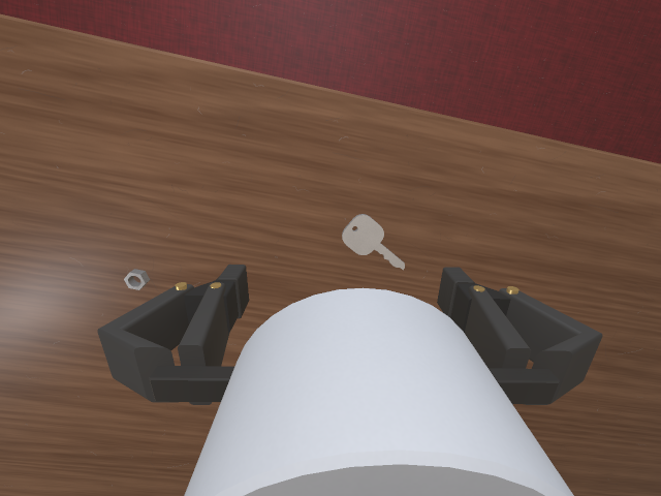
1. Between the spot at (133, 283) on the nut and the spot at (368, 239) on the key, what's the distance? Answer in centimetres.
about 17.5 centimetres
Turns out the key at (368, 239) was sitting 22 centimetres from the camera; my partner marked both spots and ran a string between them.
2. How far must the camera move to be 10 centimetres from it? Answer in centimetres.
12 centimetres
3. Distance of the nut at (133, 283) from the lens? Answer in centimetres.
about 22.2 centimetres
